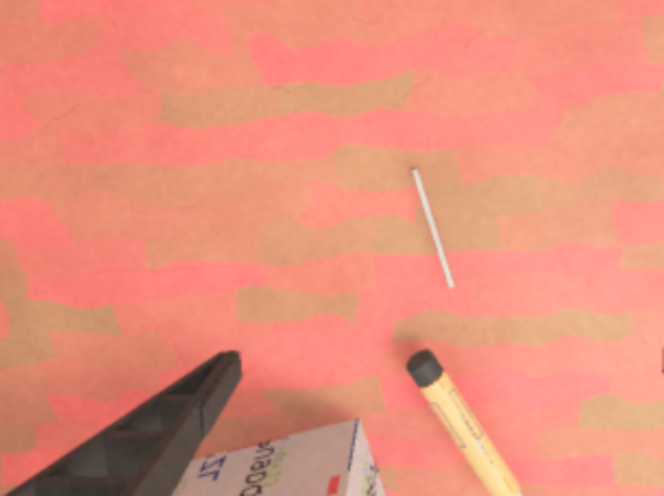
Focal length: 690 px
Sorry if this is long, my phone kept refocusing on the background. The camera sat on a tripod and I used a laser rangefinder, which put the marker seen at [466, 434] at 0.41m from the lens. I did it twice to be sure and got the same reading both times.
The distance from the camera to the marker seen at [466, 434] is 0.41m.
